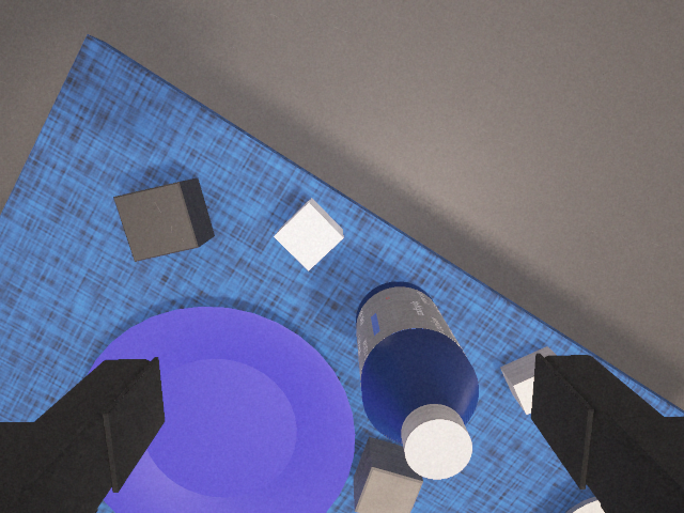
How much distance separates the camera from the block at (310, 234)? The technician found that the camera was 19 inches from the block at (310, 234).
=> 19 inches
